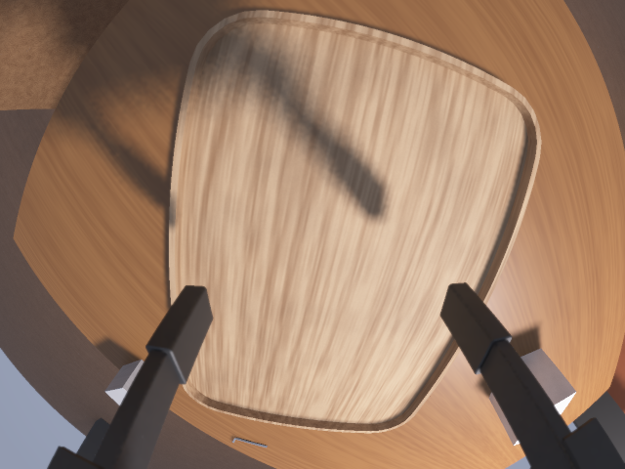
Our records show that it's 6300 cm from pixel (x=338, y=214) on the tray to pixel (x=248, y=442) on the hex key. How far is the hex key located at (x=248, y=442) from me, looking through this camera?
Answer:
~23.9 cm.
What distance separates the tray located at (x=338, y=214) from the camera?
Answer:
~15 cm.
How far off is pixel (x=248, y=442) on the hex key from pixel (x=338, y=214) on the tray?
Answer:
6300 cm can't be right. It looks like about 28 cm.
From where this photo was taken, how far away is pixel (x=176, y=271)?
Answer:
~15.6 cm.
